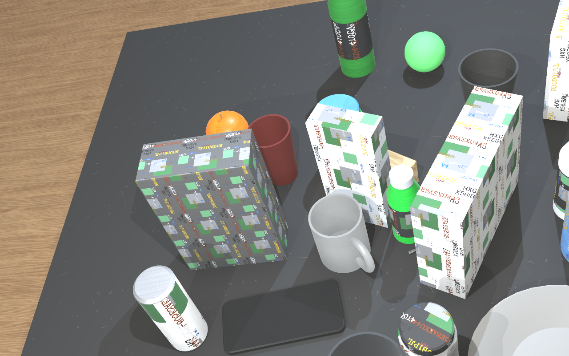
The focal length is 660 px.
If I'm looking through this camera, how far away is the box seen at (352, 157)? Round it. 33 inches
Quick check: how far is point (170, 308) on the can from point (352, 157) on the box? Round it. 11 inches
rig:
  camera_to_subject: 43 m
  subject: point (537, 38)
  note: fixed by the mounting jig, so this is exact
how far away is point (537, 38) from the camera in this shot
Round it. I think there's been a mix-up: it looks like 43 inches, not 43 m.
